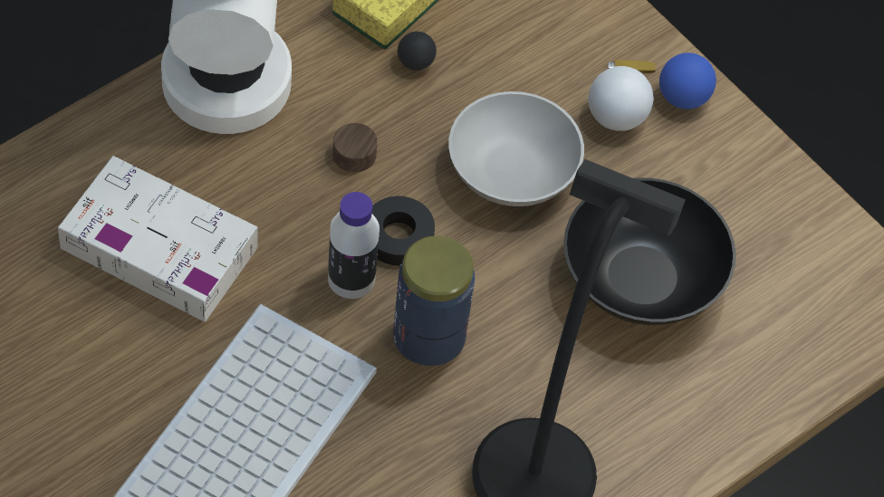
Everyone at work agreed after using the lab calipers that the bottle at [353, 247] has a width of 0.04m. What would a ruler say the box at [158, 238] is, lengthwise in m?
0.15m
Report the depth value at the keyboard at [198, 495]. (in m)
1.86m
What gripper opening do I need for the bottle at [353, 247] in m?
0.04m
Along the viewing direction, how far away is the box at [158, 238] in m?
1.96m
